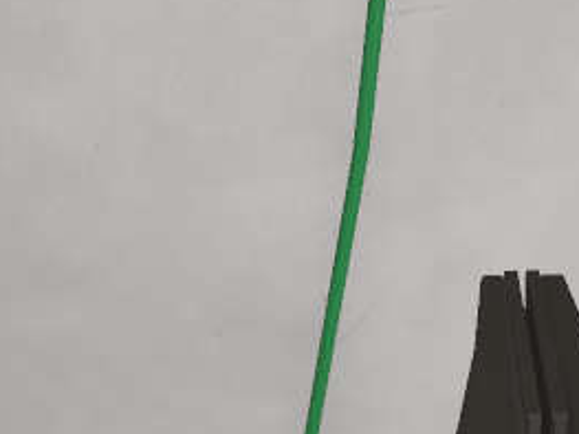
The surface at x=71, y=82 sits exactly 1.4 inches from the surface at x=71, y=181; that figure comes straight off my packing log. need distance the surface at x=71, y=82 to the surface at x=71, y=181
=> 1.4 inches
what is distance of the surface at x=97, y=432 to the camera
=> approx. 15.6 inches
